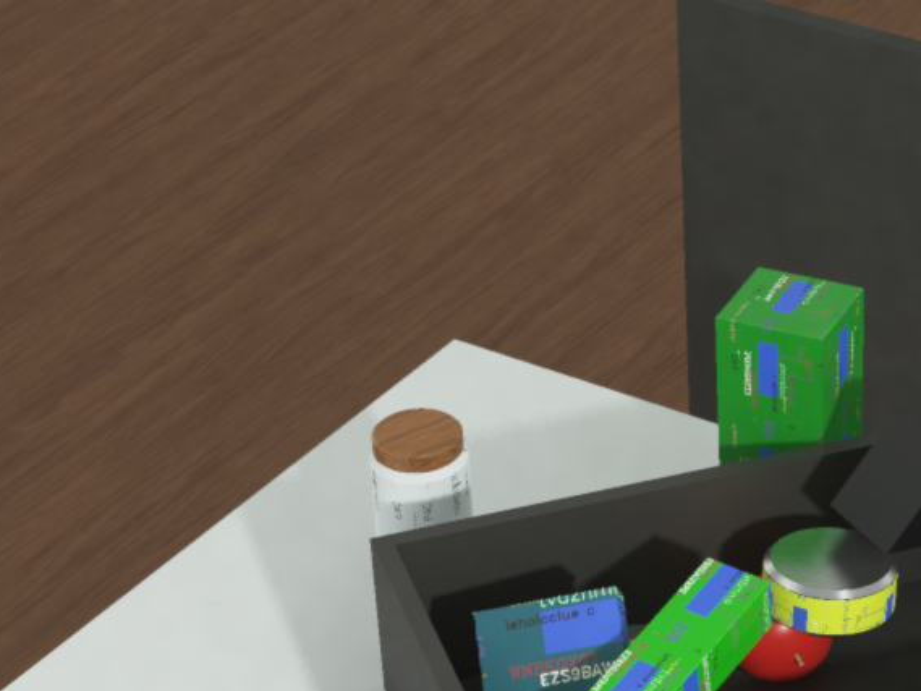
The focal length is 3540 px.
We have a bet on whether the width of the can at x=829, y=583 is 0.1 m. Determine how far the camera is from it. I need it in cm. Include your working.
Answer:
Real size: about 7.8 cm
Opposite edges: (771, 582), (895, 582)
Apparent size = 895 - 771 = 124 px
Distance from the camera = focal length * real size / apparent size = 3540 * 7.8 / 124 = 222.7 cm
